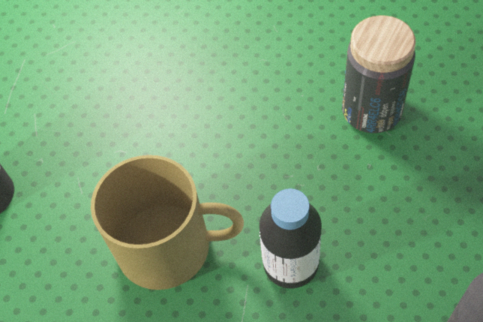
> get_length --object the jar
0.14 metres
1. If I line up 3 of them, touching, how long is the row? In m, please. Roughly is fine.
0.42 metres.
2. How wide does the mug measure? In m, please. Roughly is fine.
0.14 metres.
